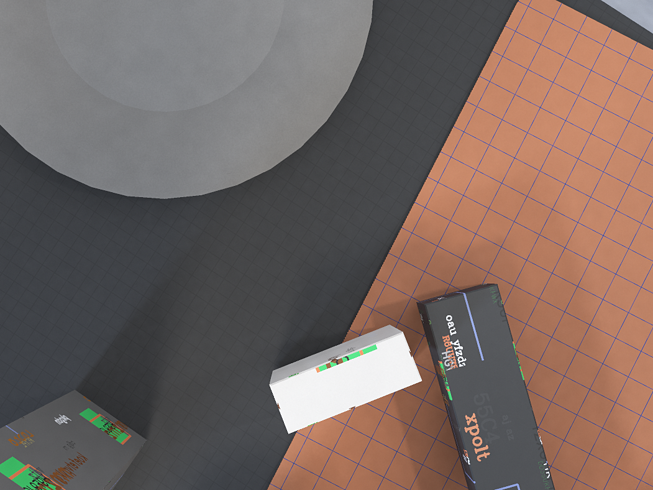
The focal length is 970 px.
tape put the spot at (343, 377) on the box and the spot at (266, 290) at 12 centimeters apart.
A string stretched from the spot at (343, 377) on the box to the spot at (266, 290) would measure 12 centimeters.
